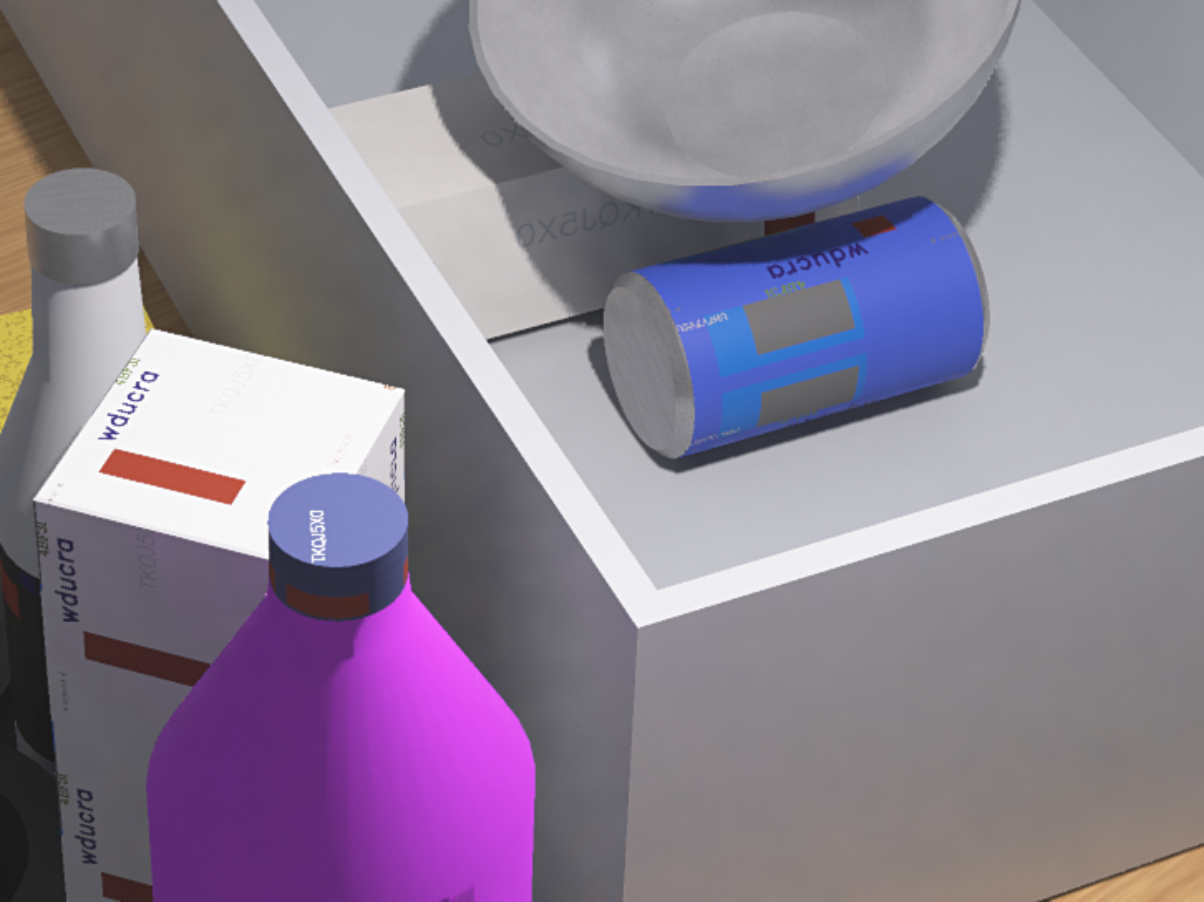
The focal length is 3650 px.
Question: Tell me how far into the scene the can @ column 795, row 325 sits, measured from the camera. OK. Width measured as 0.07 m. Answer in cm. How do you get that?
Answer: Actual size = 7.0 cm (from the question)
Endpoints: (773, 235), (820, 414)
Size in the image = √((820 - 773)² + (414 - 235)²) = 185 px
Depth = focal length × actual size / size in the image = 3650 × 7.0 / 185 = 138.1 cm
